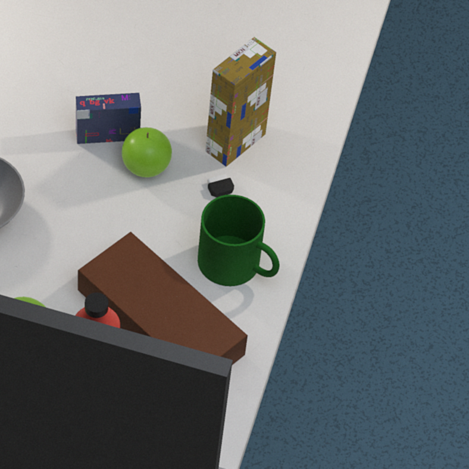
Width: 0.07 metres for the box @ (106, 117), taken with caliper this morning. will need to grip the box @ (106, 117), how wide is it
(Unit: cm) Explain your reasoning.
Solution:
True span ≈ 7.0 cm (from the question)
No estimate is needed, so the answer is 7.0 cm.
